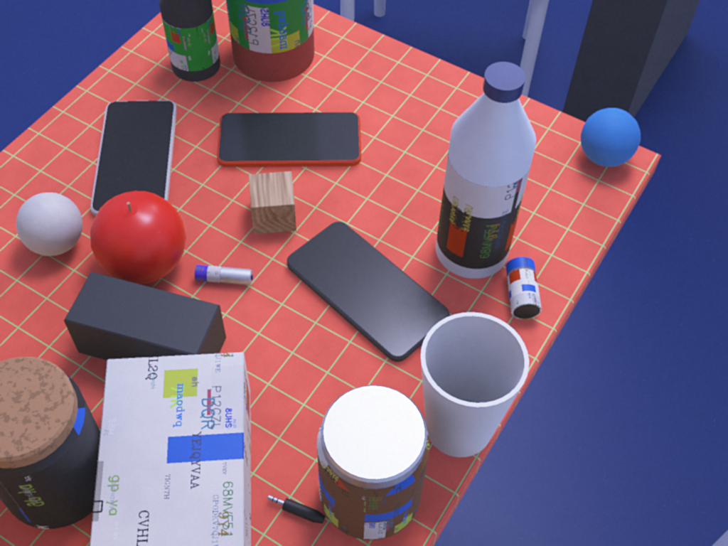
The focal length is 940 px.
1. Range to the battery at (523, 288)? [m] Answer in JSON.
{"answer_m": 0.817}
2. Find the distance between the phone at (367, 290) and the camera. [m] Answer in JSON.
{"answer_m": 0.834}
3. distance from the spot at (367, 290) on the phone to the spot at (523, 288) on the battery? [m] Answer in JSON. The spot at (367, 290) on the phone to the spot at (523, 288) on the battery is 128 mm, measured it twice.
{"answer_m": 0.128}
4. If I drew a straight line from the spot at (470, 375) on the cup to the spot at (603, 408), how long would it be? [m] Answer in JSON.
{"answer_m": 1.027}
